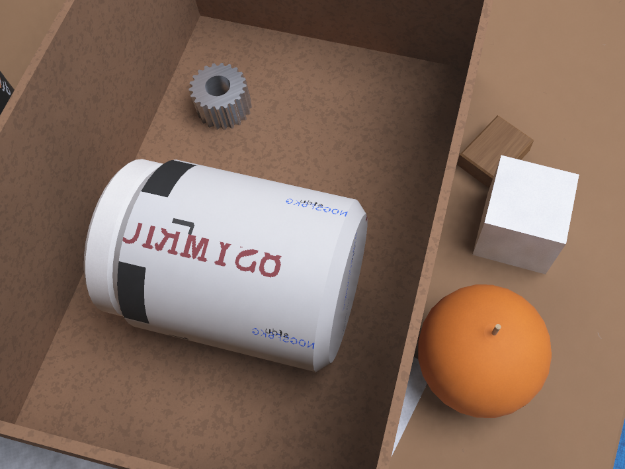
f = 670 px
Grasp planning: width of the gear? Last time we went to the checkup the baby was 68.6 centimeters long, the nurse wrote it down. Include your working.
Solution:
Distance from the camera ~ 41.6 cm
Endpoints: (193, 104), (247, 88)
Size in the image = sqrt((247 - 193)**2 + (104 - 88)**2) = 56 px
Real size = distance from the camera * size in the image / focal length = 41.6 * 56 / 670 = 3.5 cm
